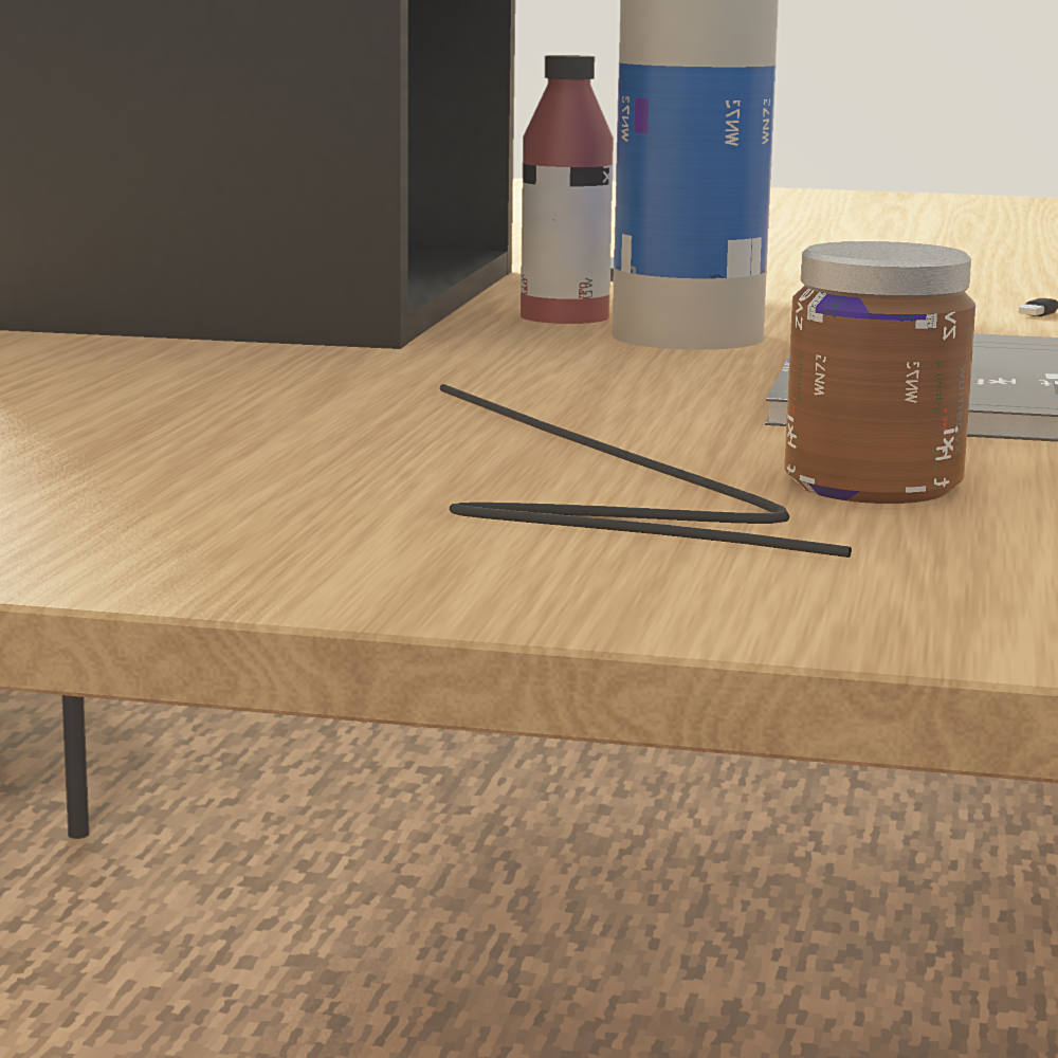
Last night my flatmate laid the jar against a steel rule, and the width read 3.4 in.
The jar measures 3.4 in across.
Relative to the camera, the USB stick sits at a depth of 62.4 in.
